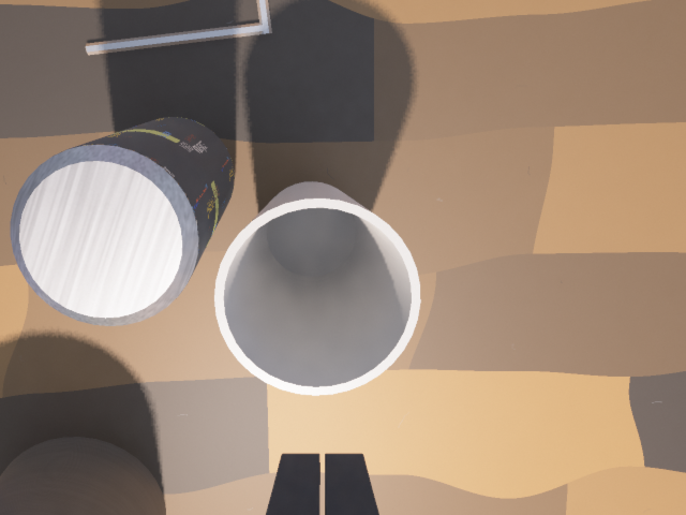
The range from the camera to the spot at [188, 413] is 36 cm.
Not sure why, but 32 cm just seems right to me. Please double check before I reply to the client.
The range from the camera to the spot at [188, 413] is 36 cm.
